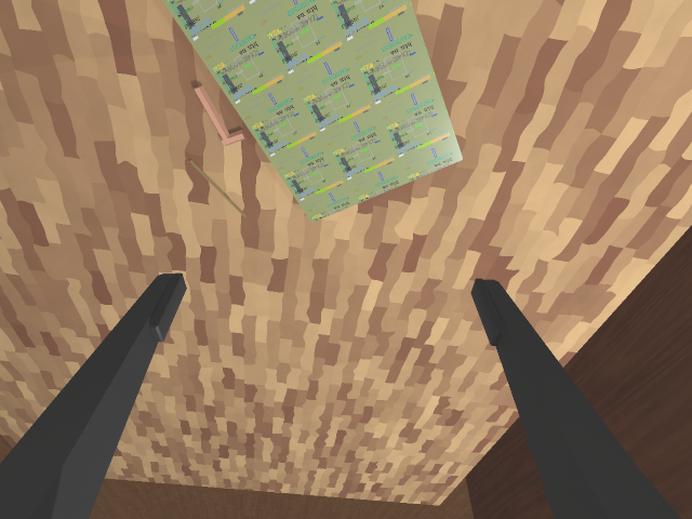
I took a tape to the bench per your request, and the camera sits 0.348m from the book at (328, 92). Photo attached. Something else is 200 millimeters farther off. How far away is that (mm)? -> That would be 548 millimeters.
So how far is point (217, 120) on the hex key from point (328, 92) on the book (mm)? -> Going straight from point (217, 120) on the hex key to point (328, 92) on the book covers 125 millimeters.
